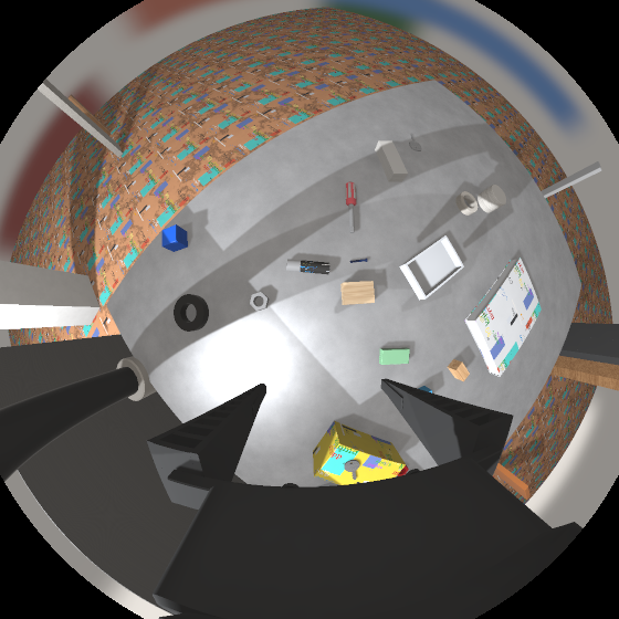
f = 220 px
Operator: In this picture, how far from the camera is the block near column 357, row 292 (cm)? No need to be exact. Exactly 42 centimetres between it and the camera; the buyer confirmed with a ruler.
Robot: 42 centimetres
